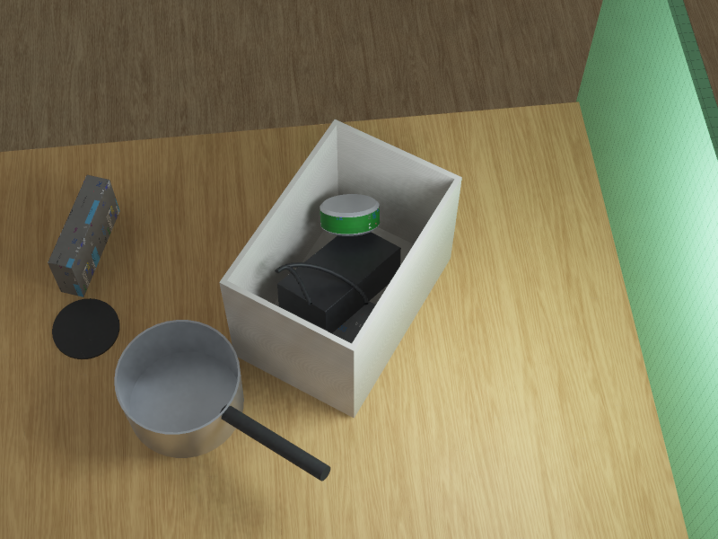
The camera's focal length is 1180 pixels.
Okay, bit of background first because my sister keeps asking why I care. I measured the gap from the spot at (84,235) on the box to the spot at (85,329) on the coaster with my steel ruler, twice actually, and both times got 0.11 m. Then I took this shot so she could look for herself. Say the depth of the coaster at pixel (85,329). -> Roughly 1.38 m.
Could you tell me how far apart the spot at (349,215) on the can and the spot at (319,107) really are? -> Roughly 1.08 m.
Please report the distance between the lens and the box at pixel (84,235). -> Roughly 1.36 m.
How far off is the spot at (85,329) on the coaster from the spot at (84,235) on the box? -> 0.11 m.
